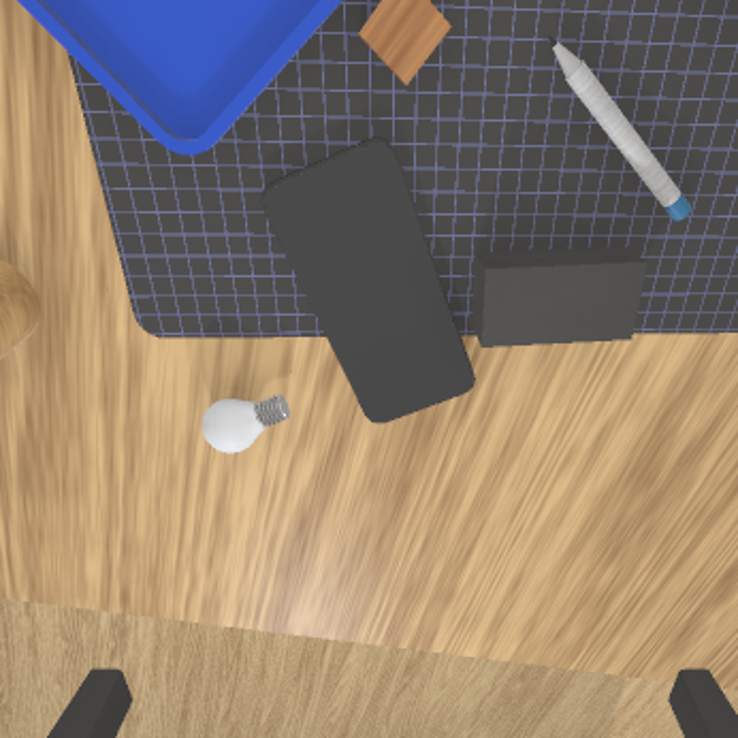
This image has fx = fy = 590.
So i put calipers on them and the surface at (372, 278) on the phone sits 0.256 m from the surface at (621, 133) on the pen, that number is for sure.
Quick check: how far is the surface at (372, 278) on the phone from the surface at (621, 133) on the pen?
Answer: 0.256 m
